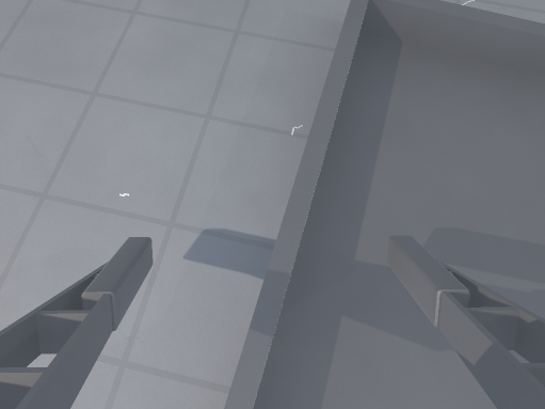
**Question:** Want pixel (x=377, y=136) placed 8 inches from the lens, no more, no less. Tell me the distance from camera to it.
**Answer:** 7.9 inches

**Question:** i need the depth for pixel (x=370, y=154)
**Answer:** 7.8 inches

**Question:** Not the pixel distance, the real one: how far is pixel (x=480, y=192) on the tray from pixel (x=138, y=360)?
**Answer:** 5.7 inches

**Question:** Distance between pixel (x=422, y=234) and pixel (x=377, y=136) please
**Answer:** 1.8 inches

